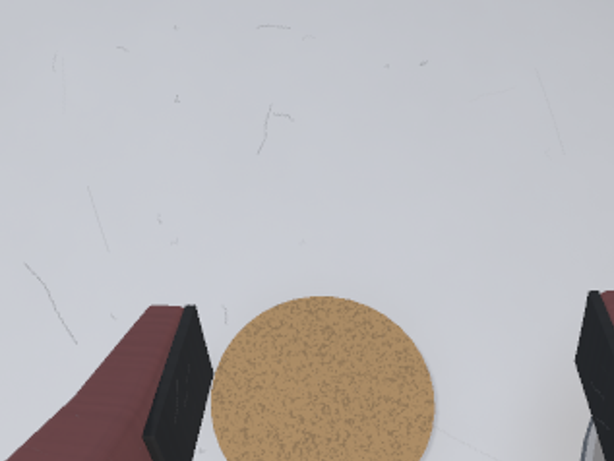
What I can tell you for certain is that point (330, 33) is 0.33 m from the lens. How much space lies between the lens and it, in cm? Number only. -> 33
